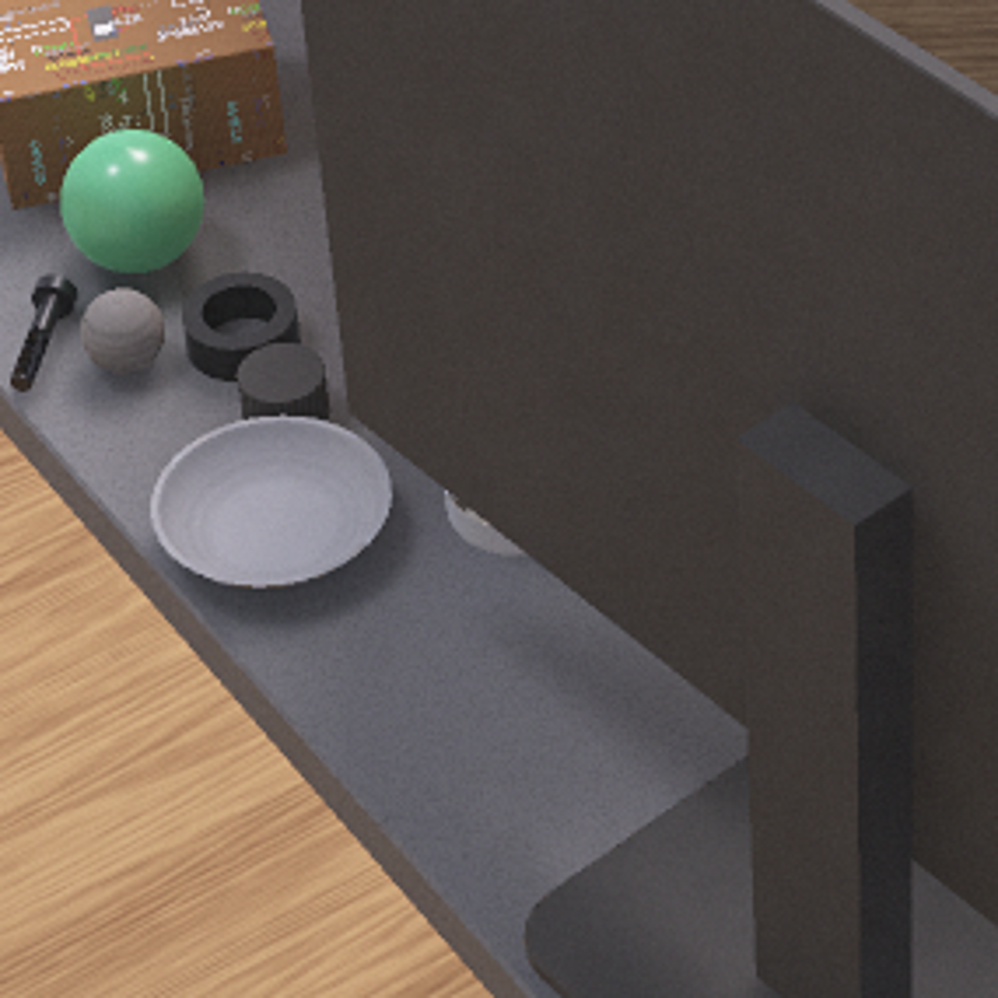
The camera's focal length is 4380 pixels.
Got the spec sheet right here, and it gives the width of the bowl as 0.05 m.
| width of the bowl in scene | 0.05 m |
